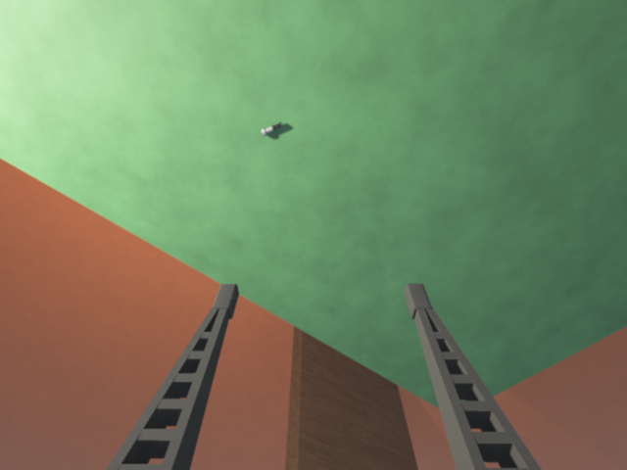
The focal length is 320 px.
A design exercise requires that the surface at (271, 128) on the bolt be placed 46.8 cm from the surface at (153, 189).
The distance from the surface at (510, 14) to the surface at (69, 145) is 54.1 cm.
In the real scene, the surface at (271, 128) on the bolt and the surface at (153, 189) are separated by 19 cm, point to point.
